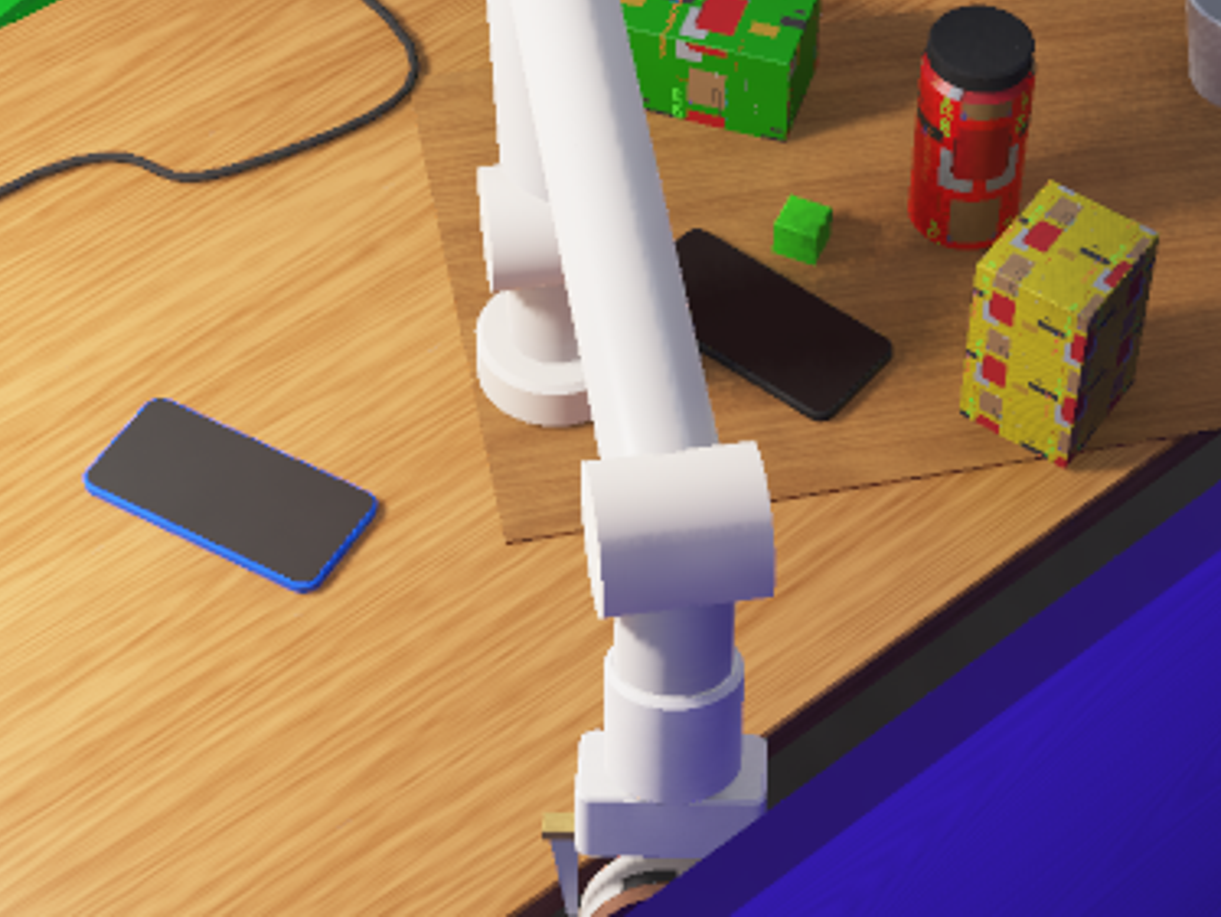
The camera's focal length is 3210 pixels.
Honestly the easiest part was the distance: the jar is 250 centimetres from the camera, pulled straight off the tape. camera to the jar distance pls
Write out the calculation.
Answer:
Depth ≈ 250.0 cm (as stated)
Answer: 250.0 cm
